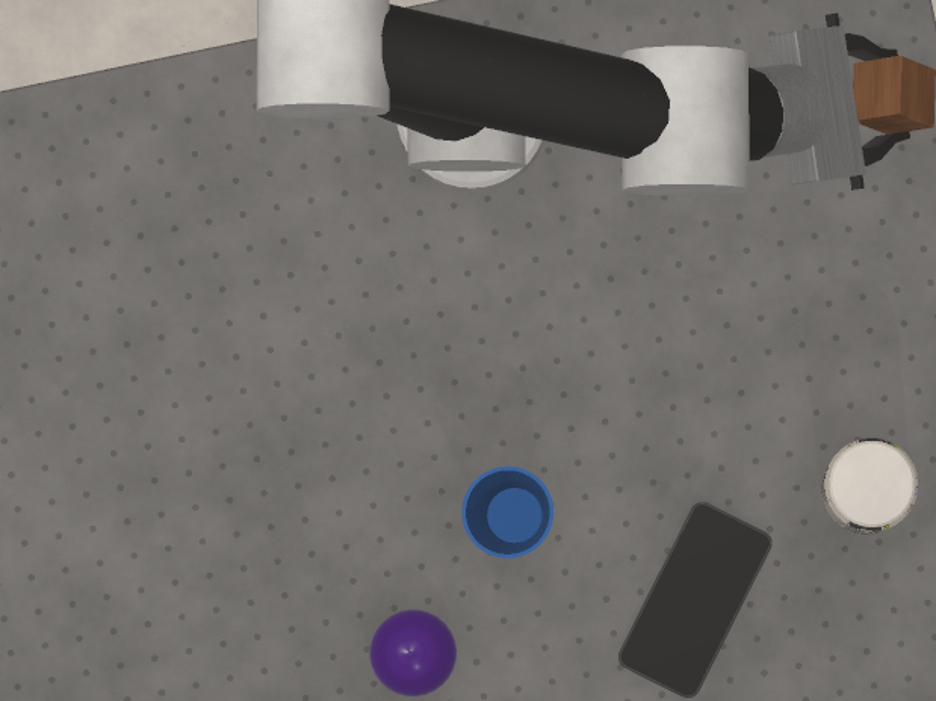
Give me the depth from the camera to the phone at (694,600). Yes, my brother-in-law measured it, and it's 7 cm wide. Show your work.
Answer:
Actual span = 7.0 cm (your figure)
Edge pixels: (656, 580), (733, 619)
Span in pixels = √((733 − 656)² + (619 − 580)²) = 86 px
Focal length ≈ 4410 px
Distance from the camera = focal length × actual span ÷ span in pixels = 4410 × 7.0 ÷ 86 = 359.0 cm
